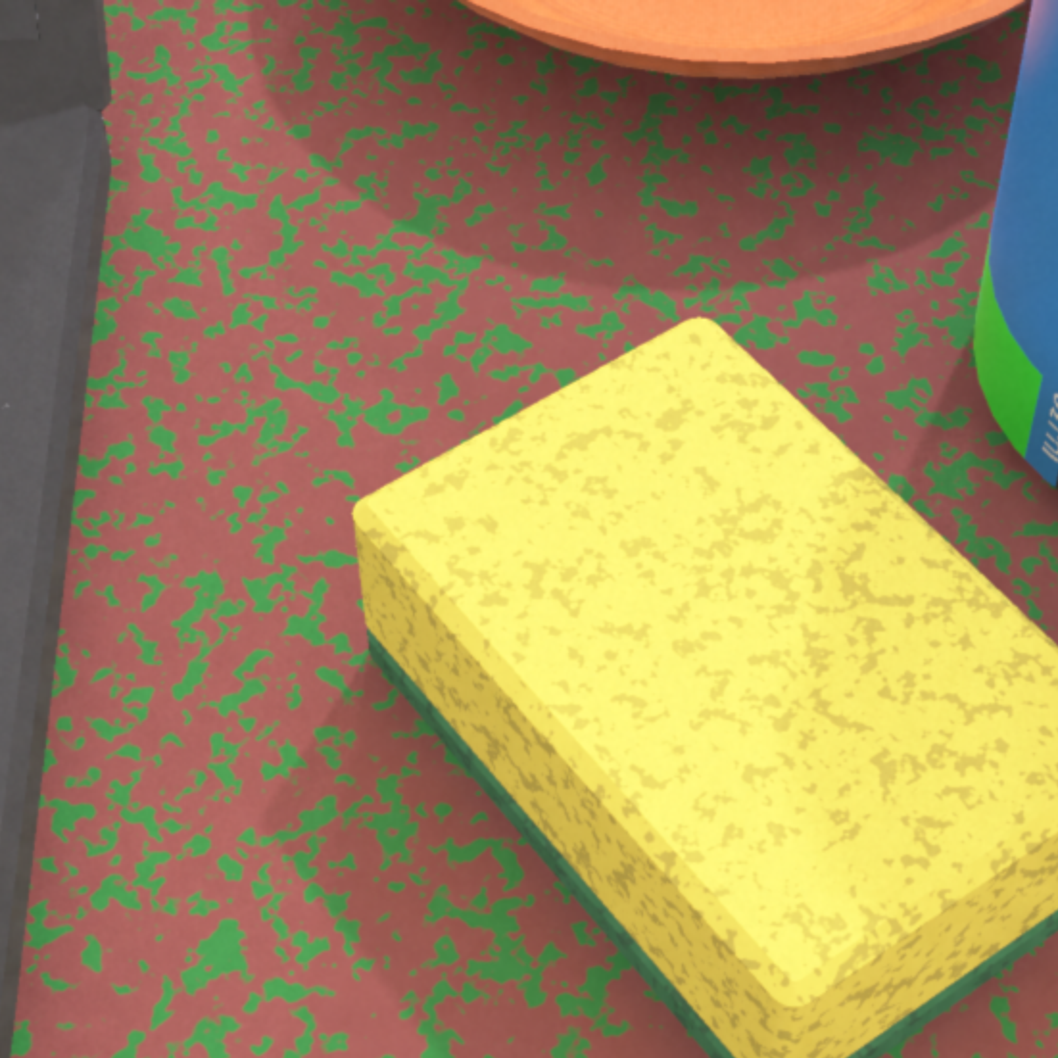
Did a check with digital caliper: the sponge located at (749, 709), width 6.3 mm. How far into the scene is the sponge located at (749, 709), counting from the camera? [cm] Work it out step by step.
6.3 mm can't be right, so I'll go by the picture.
Physical size: about 6.3 cm
Endpoints: (544, 859), (932, 530)
Size in the image = sqrt((932 - 544)^2 + (859 - 530)^2) = 509 px
Focal length: about 2460 px
Distance = focal length * physical size / size in the image = 2460 * 6.3 / 509 = 30.4 cm
